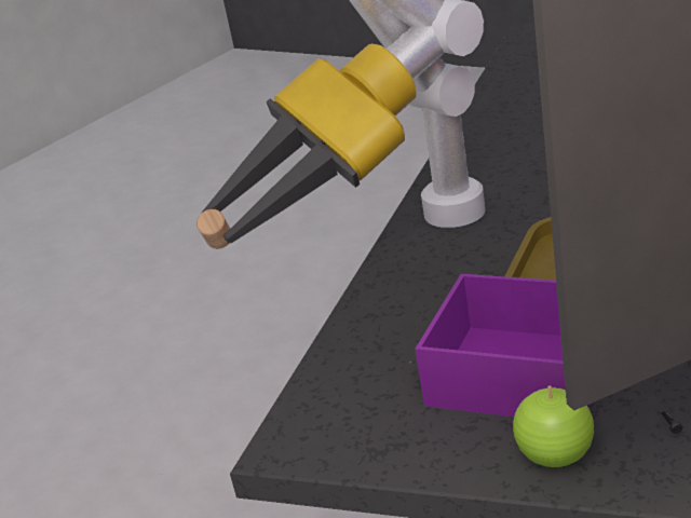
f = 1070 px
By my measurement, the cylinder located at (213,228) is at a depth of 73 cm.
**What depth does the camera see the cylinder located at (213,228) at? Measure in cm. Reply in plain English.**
From what you told me, 73 cm.

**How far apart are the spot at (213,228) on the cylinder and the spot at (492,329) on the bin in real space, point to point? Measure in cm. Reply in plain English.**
I get 20.4 cm.

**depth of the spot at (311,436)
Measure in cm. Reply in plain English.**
Depth: 67 cm.

